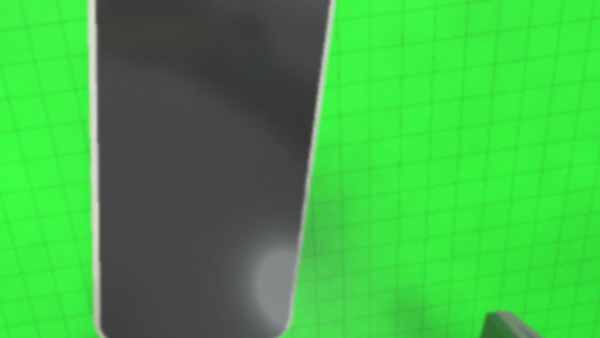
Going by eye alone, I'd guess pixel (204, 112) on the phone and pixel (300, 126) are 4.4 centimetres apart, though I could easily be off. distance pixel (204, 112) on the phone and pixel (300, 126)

About 3.2 centimetres.

